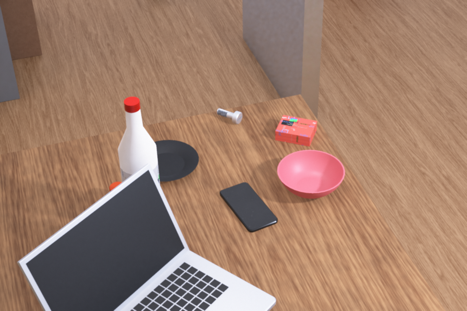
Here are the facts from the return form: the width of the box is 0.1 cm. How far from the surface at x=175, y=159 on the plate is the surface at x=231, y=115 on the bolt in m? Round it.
0.2 metres
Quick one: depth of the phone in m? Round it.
1.8 metres
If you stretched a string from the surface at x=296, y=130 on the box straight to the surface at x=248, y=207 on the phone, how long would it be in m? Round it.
0.3 metres
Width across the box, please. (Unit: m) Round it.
About 0.1 metres, going by the photo. Is 0.1 cm a typo?
